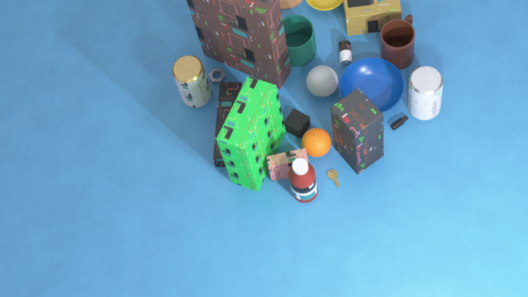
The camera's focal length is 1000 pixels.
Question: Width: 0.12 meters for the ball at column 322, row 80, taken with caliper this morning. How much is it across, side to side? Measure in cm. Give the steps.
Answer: Real size = 12.0 cm (from the question)
So the width is 12.0 cm.
